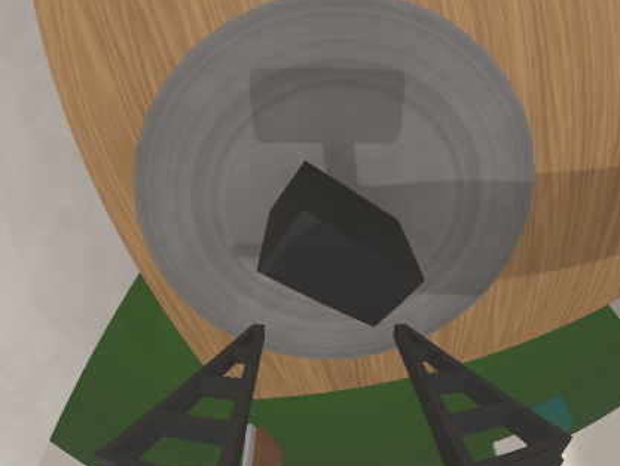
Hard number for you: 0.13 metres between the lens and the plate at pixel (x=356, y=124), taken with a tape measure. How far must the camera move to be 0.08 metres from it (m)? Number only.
0.05
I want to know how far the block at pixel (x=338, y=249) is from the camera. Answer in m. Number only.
0.109
